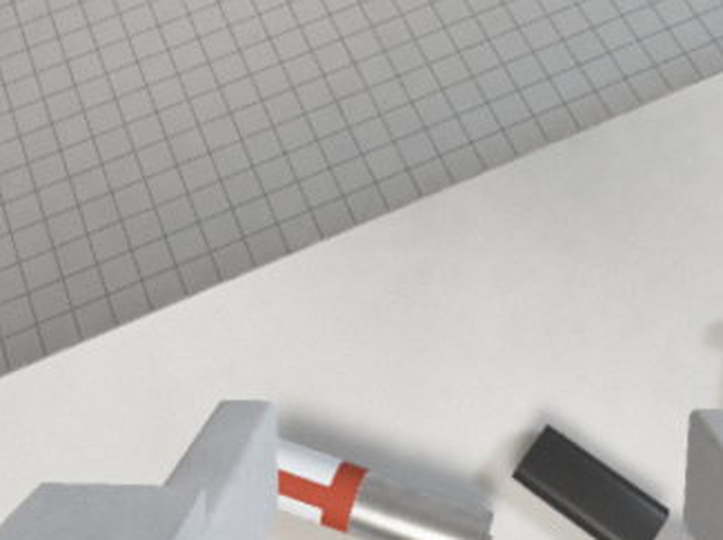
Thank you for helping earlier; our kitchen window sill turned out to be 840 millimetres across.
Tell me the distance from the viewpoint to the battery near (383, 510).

250 millimetres

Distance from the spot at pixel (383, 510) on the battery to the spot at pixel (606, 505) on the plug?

61 millimetres

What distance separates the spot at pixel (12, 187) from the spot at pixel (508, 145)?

560 millimetres

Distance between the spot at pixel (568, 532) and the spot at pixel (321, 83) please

867 millimetres

